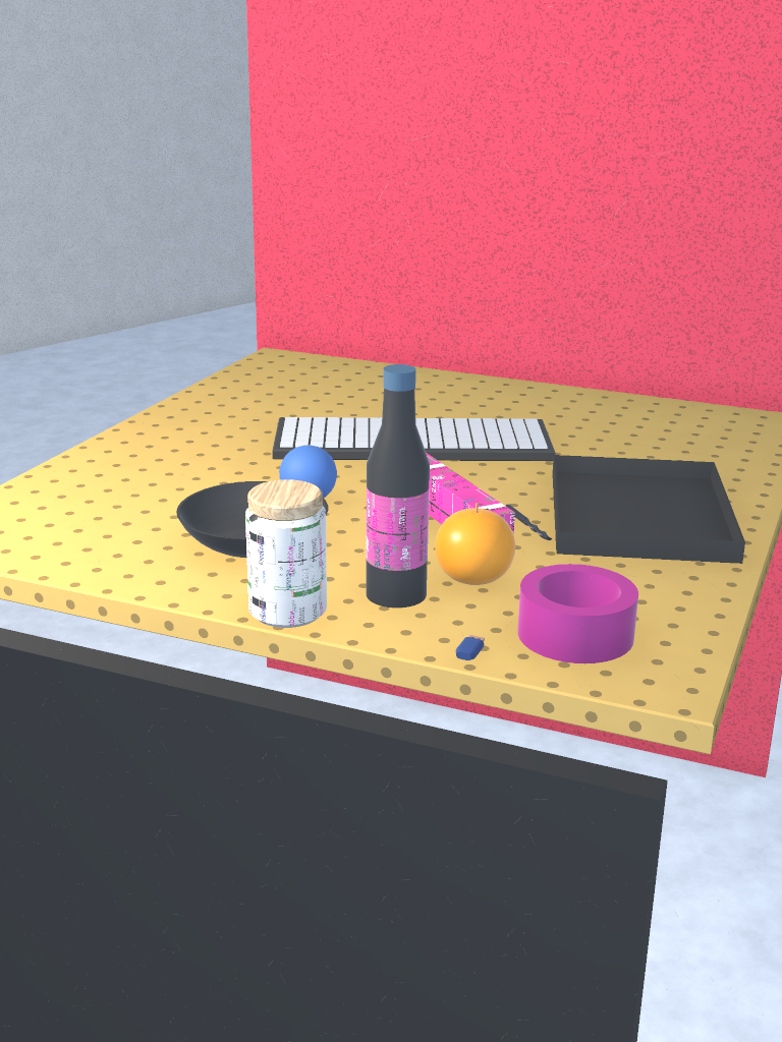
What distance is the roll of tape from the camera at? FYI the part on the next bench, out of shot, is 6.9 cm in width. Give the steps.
True size: about 10.5 cm
Edges: (519, 608), (636, 619)
Size in the image = sqrt((636 - 519)^2 + (619 - 608)^2) = 118 px
Focal length: about 1260 px
Depth = focal length * true size / size in the image = 1260 * 10.5 / 118 = 112.1 cm
